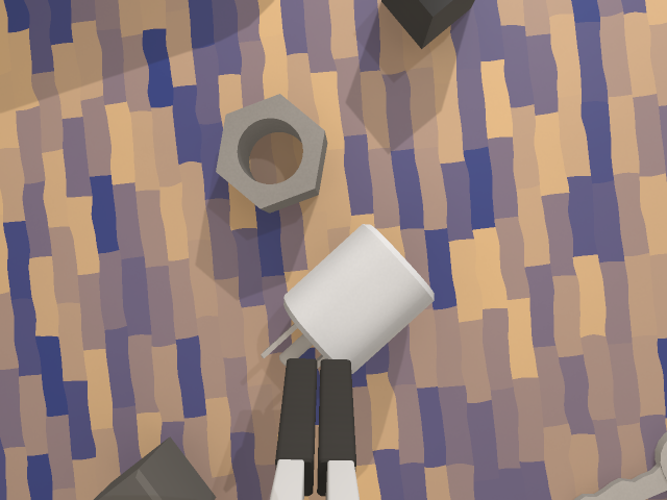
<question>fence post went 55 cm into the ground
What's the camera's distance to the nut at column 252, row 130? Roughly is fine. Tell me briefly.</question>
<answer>Depth: 15 cm.</answer>
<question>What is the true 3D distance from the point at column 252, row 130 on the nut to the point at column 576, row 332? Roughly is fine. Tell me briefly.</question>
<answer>About 13 cm, straight-line.</answer>
